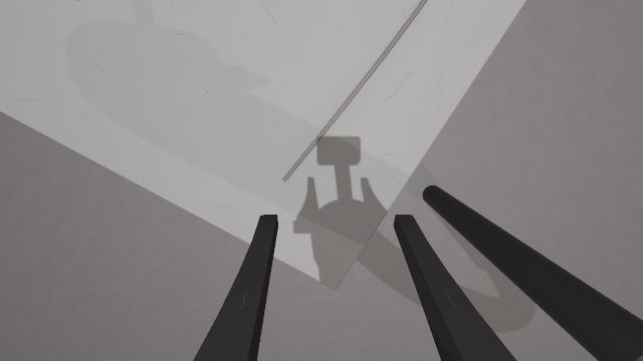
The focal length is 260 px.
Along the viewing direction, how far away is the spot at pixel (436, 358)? 1.418 metres
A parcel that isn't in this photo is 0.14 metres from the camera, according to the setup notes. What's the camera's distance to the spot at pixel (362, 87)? 0.314 metres
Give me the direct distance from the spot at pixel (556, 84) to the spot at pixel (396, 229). 1.421 metres
